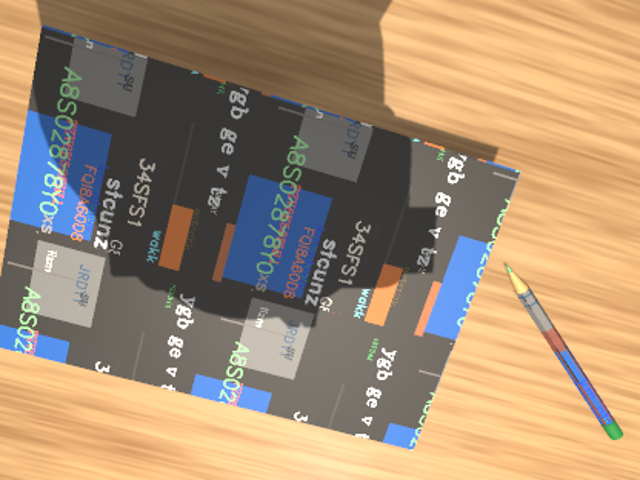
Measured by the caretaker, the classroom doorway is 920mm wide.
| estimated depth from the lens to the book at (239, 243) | 217mm. |
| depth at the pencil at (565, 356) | 267mm. |
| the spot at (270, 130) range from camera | 208mm. |
